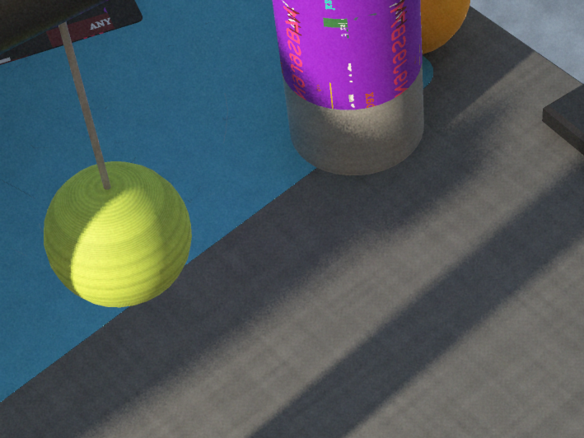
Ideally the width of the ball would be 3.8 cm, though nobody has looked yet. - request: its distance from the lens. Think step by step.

Real span: about 3.9 cm
Edge pixels: (44, 234), (191, 234)
Span in pixels = 191 - 44 = 147 px
Focal length: about 1510 px
Distance = focal length * real span / span in pixels = 1510 * 3.9 / 147 = 40.1 cm
